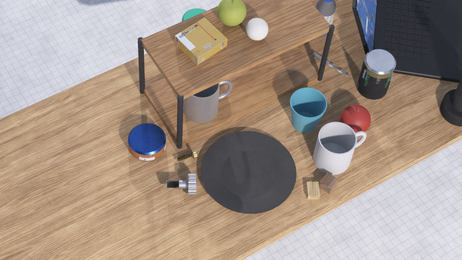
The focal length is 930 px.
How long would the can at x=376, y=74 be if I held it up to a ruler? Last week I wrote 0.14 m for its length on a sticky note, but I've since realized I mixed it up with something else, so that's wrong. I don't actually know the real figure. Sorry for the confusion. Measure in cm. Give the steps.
Depth ≈ 217.6 cm
Edge pixels: (367, 98), (384, 49)
Apparent span = √((384 - 367)² + (98 - 49)²) = 52 px
Actual span = depth · apparent span / focal length = 217.6 · 52 / 930 = 12.2 cm
